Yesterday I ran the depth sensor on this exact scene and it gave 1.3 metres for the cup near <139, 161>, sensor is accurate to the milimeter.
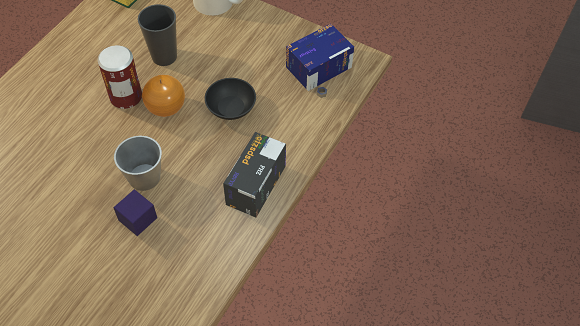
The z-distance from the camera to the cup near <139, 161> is 1.3 metres.
